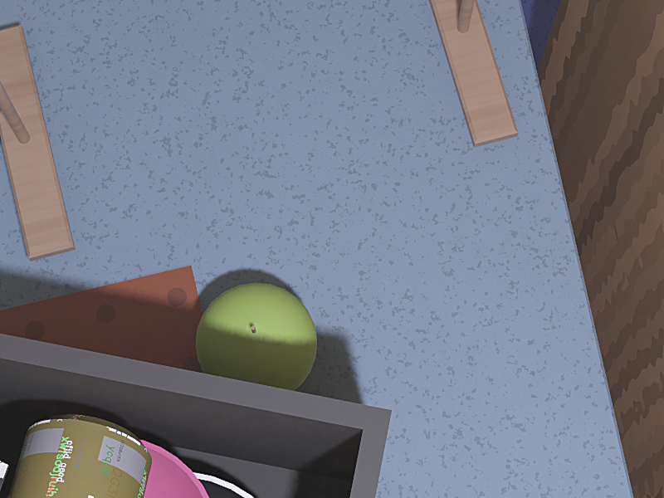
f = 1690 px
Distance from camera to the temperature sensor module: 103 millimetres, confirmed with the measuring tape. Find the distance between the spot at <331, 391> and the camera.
roughly 1076 millimetres
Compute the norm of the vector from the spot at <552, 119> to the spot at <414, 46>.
roughly 504 millimetres
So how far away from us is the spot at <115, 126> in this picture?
roughly 1122 millimetres
